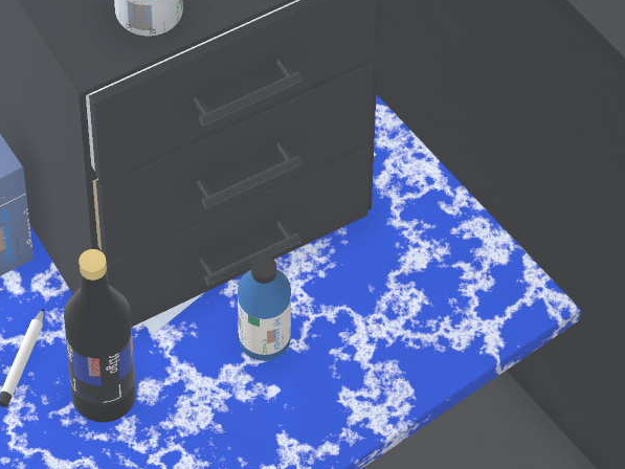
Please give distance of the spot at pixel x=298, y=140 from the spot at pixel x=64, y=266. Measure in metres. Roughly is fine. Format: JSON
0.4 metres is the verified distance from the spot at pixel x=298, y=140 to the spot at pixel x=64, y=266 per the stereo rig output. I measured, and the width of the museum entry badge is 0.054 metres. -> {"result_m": 0.4}
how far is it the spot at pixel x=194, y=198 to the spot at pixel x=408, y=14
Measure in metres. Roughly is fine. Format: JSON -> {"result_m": 0.8}
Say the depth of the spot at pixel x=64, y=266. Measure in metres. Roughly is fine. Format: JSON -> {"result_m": 4.8}
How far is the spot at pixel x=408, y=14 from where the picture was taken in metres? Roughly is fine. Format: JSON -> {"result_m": 5.3}
